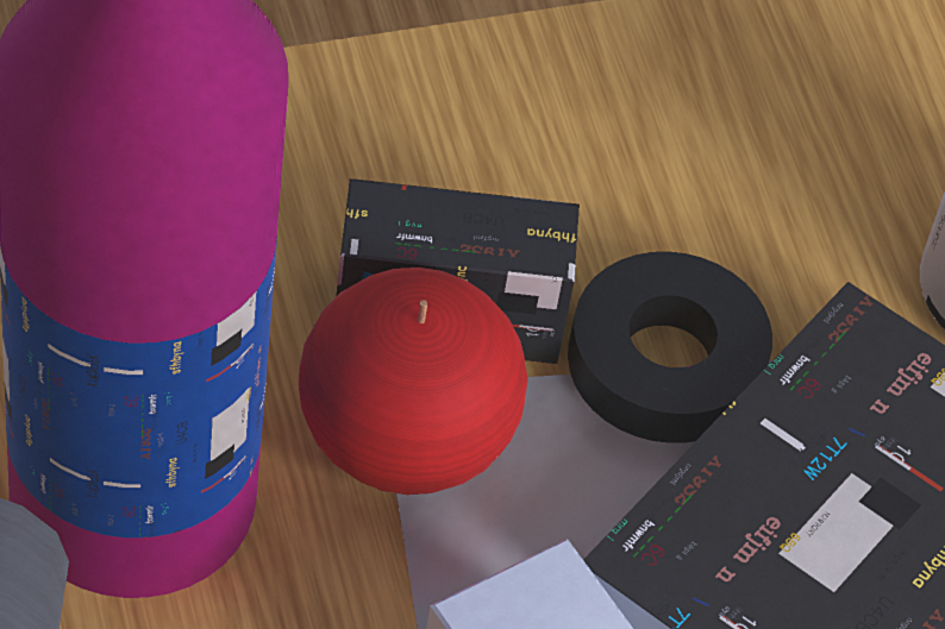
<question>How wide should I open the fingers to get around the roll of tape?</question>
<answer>Around 7 cm</answer>
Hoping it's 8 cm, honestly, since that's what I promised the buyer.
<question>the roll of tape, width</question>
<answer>Around 7 cm</answer>
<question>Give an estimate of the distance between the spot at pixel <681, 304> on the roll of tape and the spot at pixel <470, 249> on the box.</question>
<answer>Around 8.9 cm</answer>
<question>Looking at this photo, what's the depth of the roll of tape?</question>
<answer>Around 121.1 cm</answer>
